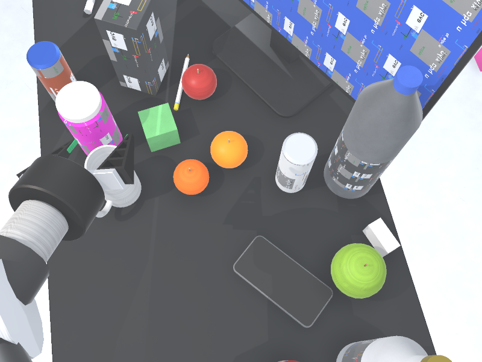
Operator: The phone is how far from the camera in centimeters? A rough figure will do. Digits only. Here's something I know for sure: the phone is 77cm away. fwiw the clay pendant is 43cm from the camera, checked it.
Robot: 77
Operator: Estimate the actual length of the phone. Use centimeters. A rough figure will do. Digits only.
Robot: 15
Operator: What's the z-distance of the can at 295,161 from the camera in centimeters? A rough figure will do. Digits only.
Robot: 71
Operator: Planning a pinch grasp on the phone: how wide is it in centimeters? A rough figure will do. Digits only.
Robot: 7
